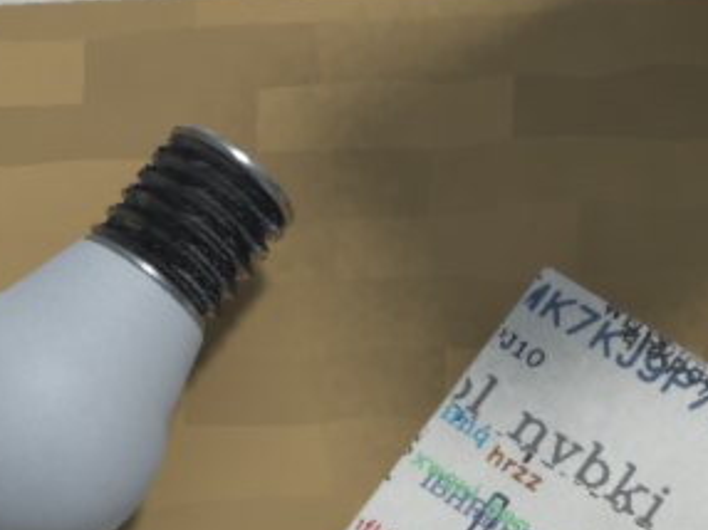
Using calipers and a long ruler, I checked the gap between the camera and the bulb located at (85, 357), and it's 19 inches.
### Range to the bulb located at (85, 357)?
You said it's 19 inches.

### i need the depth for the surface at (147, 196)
Depth: 20 inches.

